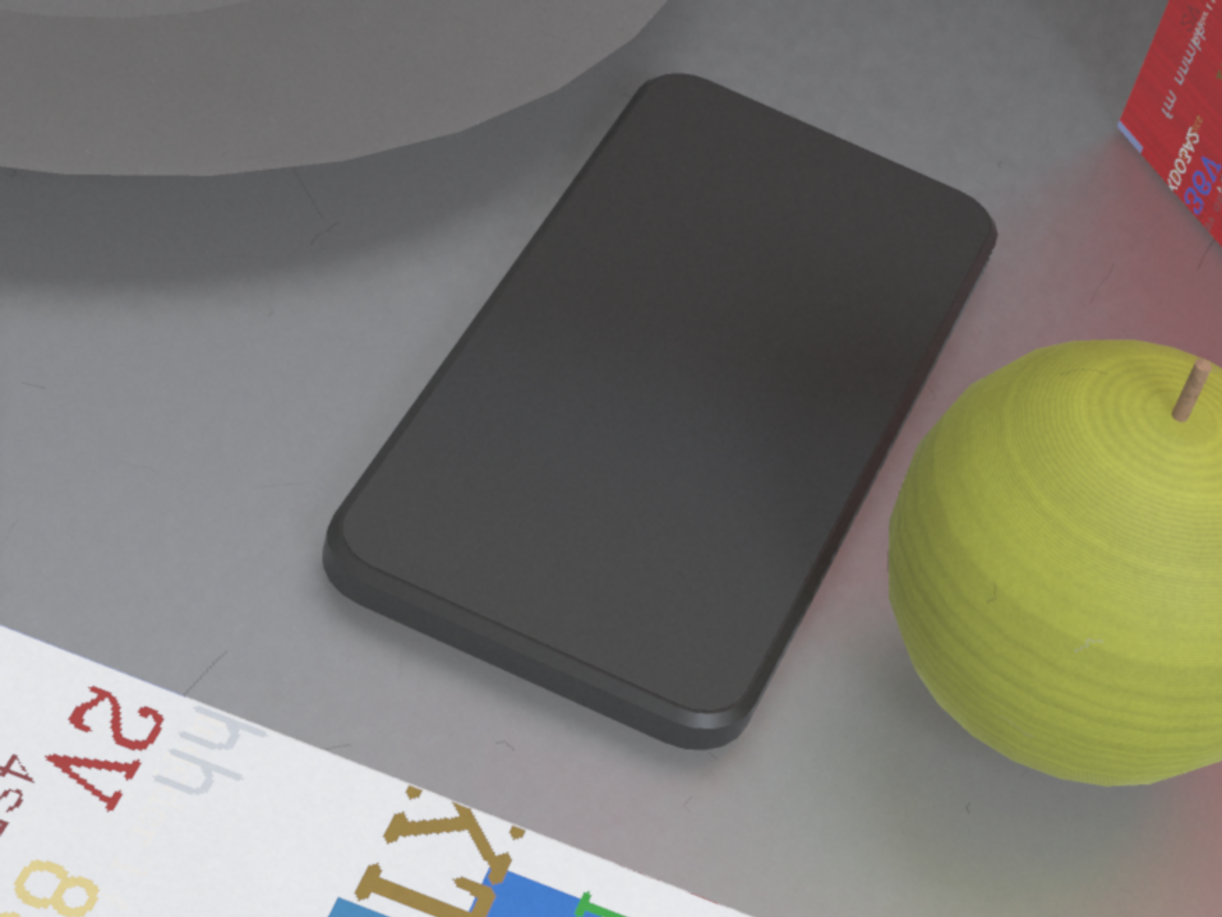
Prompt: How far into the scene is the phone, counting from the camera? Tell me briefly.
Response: The range from the camera to the phone is 19.9 inches.

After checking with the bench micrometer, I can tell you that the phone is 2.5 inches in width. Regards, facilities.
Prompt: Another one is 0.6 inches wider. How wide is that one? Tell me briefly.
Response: It works out to 3.1 inches.

